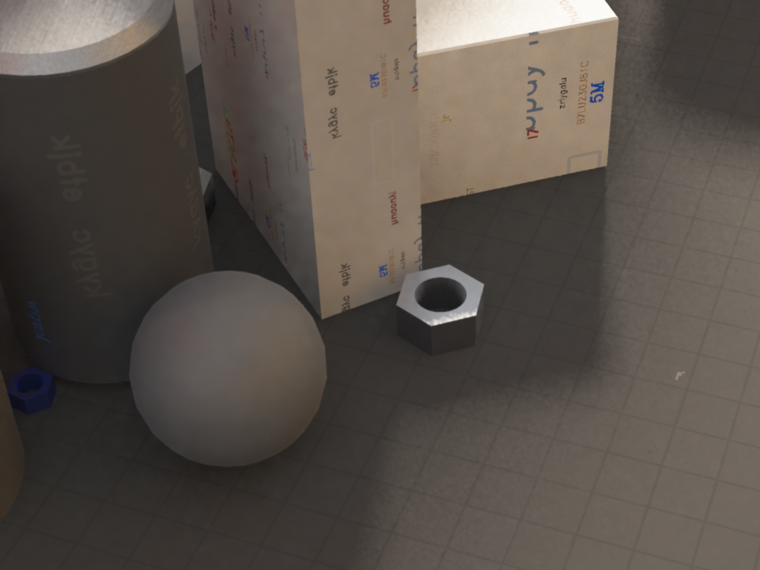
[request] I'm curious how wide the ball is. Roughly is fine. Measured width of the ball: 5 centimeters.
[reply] 5 centimeters.
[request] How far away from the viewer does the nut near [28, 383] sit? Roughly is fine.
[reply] 43 centimeters.
